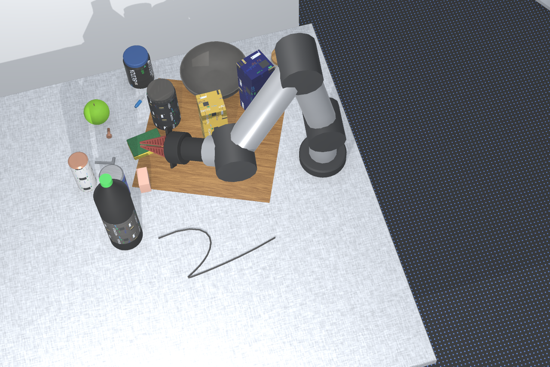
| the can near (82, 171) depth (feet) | 8 |
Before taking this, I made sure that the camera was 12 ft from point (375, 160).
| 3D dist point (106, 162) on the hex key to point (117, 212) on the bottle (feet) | 1 |
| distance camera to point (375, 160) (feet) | 12 |
